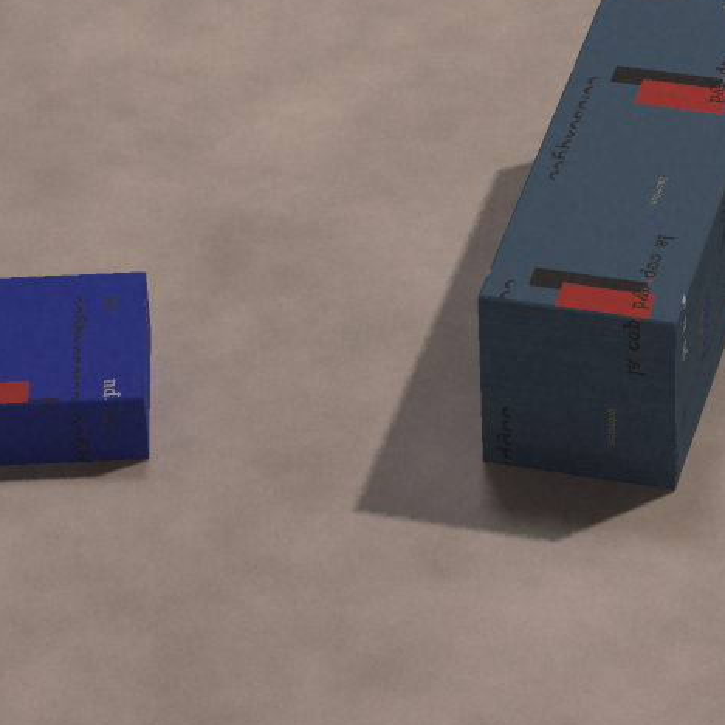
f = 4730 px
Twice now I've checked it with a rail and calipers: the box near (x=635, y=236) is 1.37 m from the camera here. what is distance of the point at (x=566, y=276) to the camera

1.36 m

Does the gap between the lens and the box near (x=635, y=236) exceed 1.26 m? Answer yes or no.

yes

